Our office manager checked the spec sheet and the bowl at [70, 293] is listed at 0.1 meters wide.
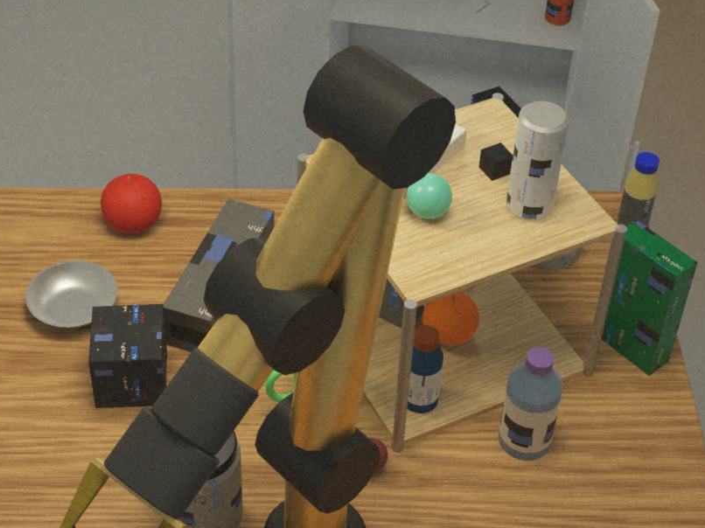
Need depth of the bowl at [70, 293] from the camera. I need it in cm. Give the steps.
Physical span = 10.0 cm (as stated)
Opposite edges: (25, 294), (116, 294)
Span in the image = 116 − 25 = 91 px
Focal length ≈ 1390 px
Distance = focal length × physical span / span in the image = 1390 × 10.0 / 91 = 152.7 cm
